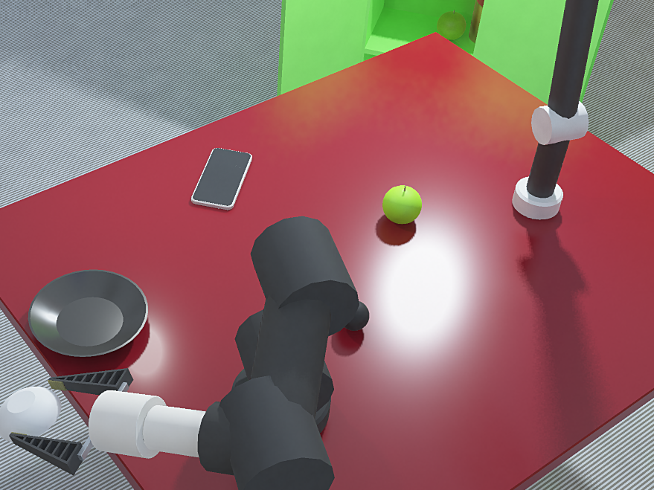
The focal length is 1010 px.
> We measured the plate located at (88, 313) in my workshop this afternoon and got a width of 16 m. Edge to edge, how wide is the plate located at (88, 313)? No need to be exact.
Roughly 16 centimetres. The 16 m figure must have the wrong number or unit.
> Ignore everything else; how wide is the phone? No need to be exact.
Approx. 7 centimetres.
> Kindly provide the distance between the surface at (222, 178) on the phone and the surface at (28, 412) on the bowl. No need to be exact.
Approx. 60 centimetres.
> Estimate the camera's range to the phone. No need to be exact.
Approx. 163 centimetres.
